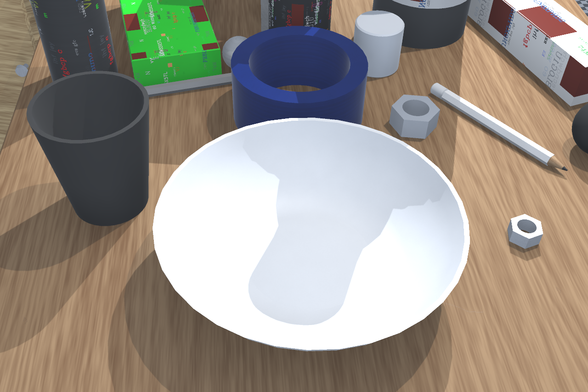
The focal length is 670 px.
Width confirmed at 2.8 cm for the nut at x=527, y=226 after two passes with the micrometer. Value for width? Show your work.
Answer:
Real size ≈ 2.8 cm (your figure)
No estimate is needed, so the answer is 2.8 cm.
